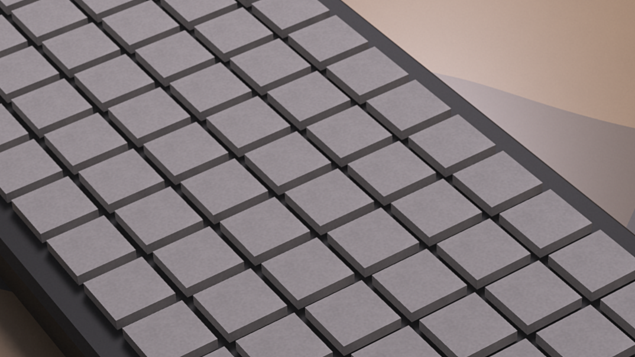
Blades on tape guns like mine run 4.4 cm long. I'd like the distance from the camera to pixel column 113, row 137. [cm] 49.4
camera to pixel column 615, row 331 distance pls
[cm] 43.1
